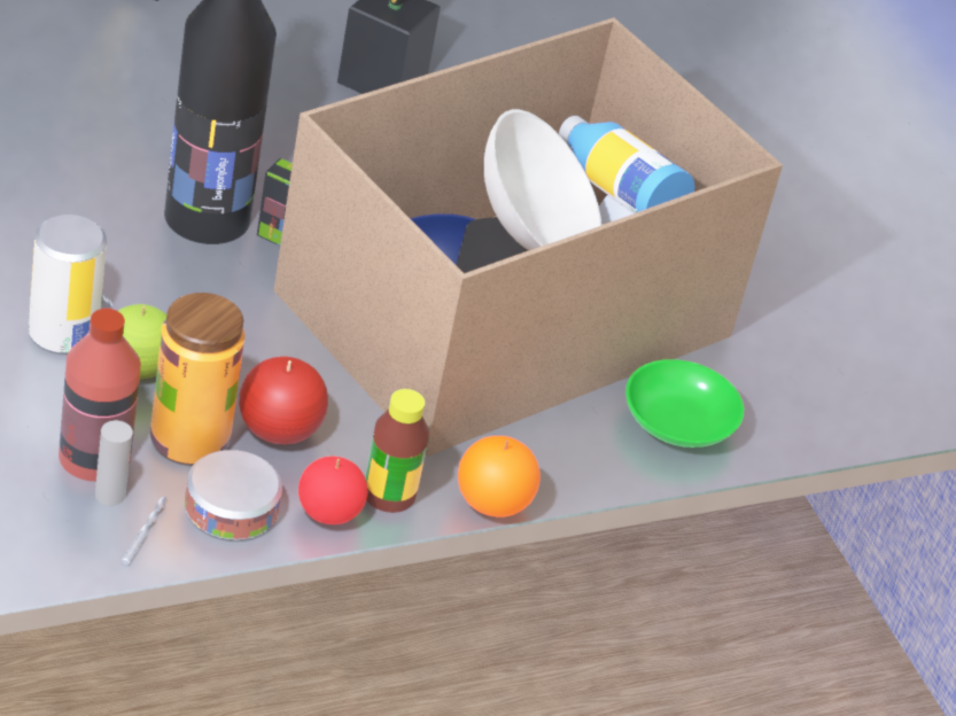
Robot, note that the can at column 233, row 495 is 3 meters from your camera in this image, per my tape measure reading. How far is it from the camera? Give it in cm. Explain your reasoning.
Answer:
Depth ≈ 300.0 cm (as stated)
So the depth is 300.0 cm.
